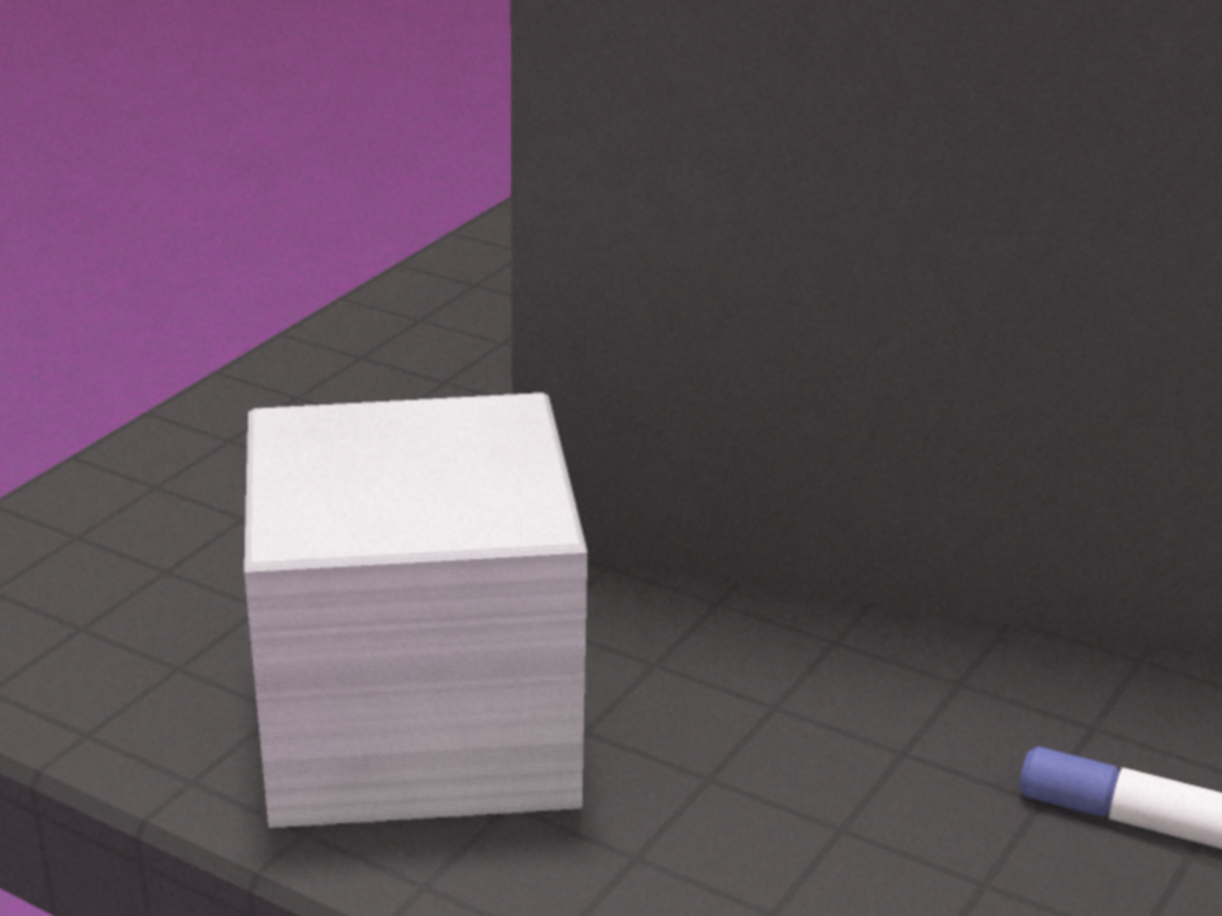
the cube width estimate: 4.5 cm
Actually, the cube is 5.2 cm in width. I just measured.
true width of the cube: 5.2 cm
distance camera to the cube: 30.6 cm
